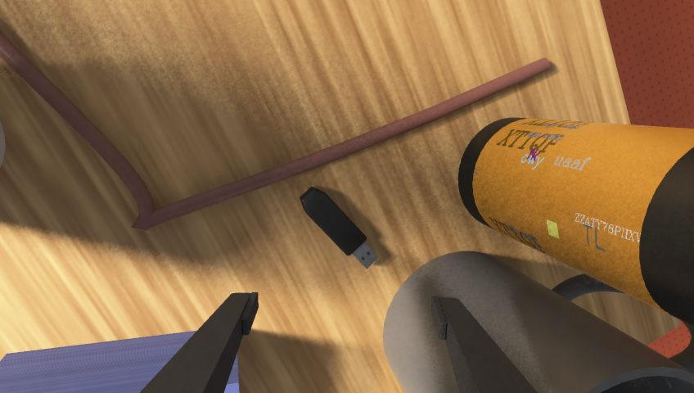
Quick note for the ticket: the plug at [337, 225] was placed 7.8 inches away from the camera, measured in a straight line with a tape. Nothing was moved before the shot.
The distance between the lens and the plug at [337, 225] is 7.8 inches.
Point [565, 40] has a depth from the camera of 8.6 inches.
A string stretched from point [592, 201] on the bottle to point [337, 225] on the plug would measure 3.8 inches.
